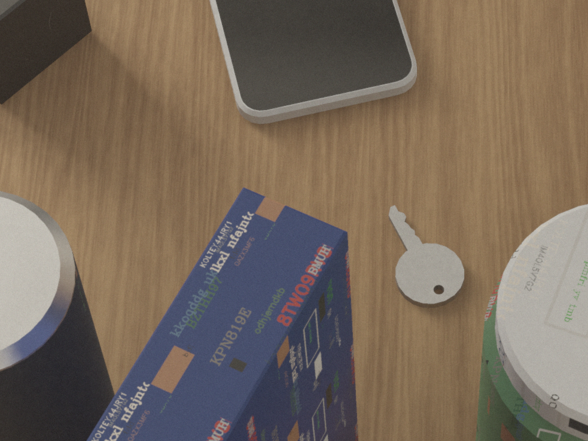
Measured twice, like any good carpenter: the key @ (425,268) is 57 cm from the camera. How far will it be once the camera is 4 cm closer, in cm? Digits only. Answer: 53
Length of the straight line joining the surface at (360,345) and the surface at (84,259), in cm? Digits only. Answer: 8
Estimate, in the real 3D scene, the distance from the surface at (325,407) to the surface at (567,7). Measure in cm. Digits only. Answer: 19
